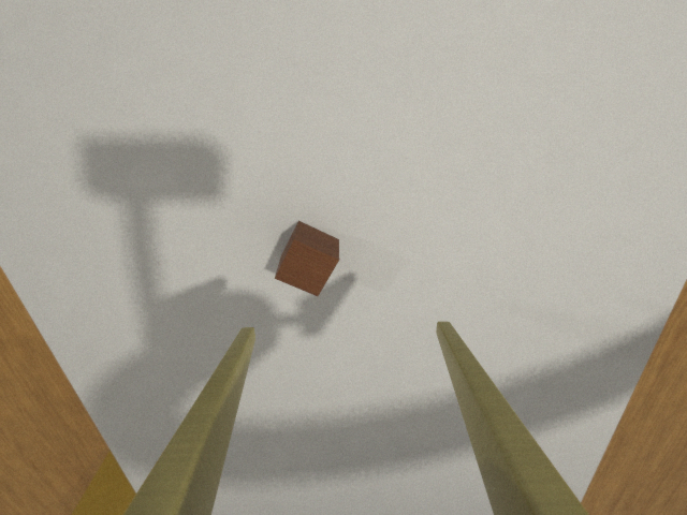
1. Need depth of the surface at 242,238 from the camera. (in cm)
27.2 cm
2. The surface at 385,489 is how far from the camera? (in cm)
43.9 cm
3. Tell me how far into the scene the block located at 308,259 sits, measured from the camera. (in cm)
24.3 cm
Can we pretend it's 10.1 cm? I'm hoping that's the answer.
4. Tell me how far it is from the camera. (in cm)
24.3 cm
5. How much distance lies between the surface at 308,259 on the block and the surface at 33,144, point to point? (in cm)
20.3 cm
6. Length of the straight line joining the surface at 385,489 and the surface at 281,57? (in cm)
48.4 cm
